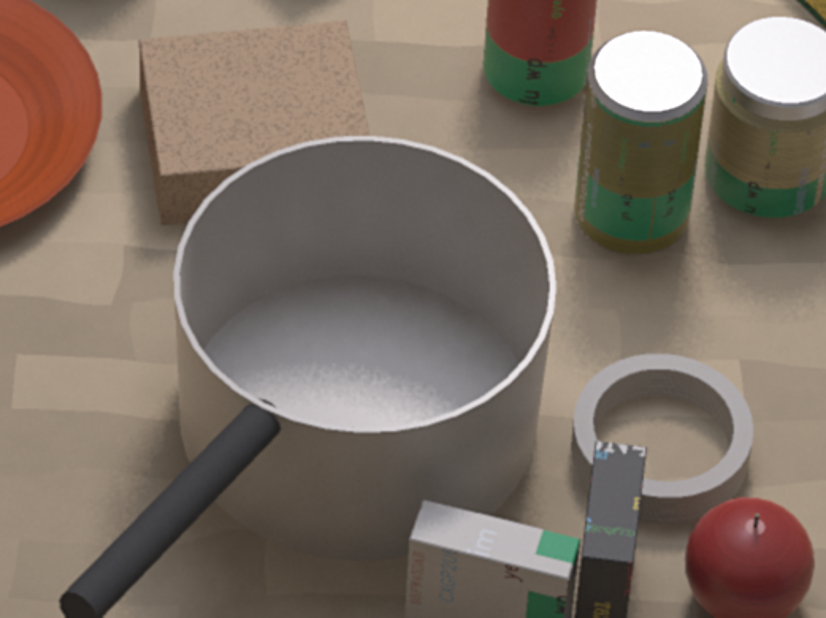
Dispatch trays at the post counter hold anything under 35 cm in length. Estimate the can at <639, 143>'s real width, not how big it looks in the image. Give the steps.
Depth ≈ 235.4 cm
Opposite edges: (580, 135), (698, 151)
Apparent size = √((698 − 580)² + (151 − 135)²) = 119 px
Focal length ≈ 4280 px
Actual size = depth × apparent size / focal length = 235.4 × 119 / 4280 = 6.5 cm
